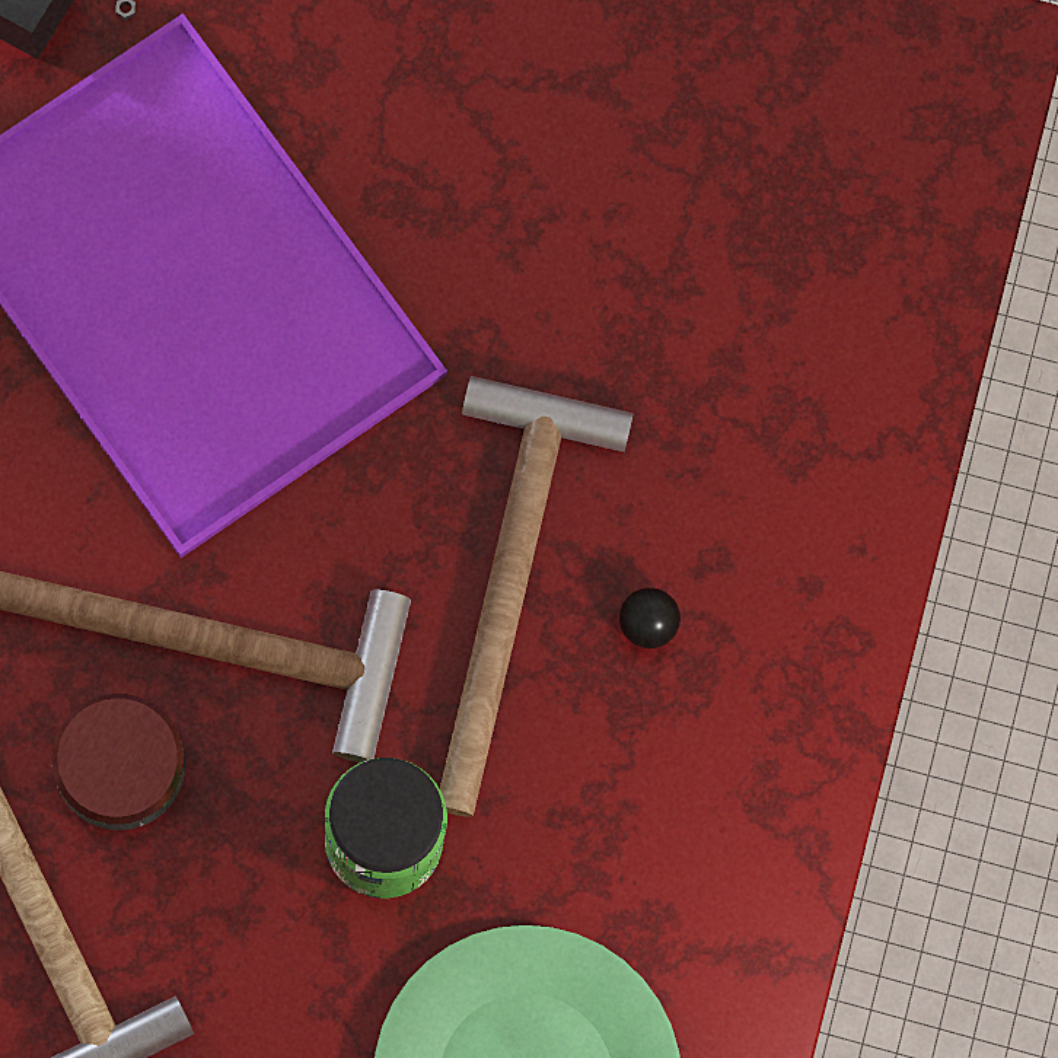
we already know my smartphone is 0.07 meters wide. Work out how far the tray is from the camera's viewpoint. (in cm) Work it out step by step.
True size ≈ 21.6 cm
Edges: (51, 376), (311, 190)
Apparent size = sqrt((311 - 51)^2 + (376 - 190)^2) = 320 px
Focal length ≈ 4020 px
Depth = focal length * true size / apparent size = 4020 * 21.6 / 320 = 271.4 cm
